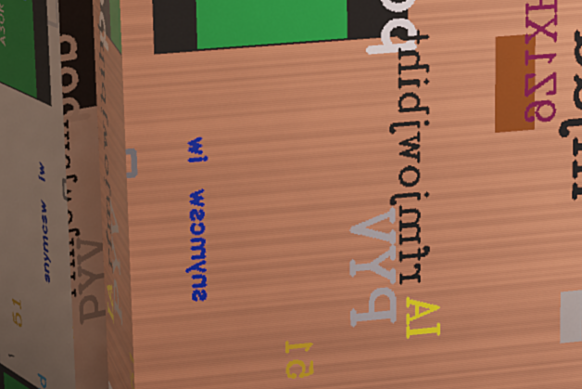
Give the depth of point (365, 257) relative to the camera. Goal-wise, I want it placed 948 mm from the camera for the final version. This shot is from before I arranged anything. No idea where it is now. 864 mm
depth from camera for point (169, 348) 857 mm
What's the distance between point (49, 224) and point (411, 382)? 147 mm
